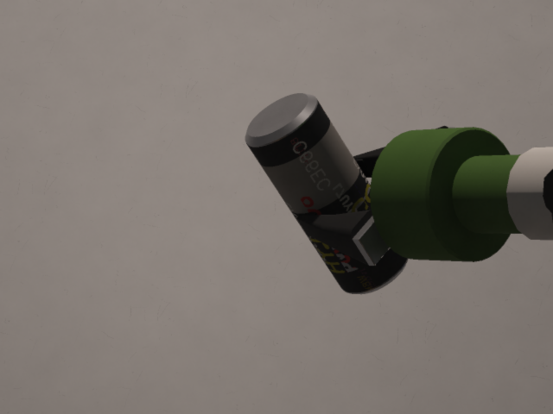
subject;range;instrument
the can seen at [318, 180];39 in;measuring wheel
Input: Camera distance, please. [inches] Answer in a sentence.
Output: That's 39 in.
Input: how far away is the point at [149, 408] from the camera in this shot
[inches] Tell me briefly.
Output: 78.7 in.
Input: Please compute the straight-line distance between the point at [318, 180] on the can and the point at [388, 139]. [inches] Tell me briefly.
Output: 48.2 in
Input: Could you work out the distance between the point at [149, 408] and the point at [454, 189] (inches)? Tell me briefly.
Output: Straight line: 45.5 in.
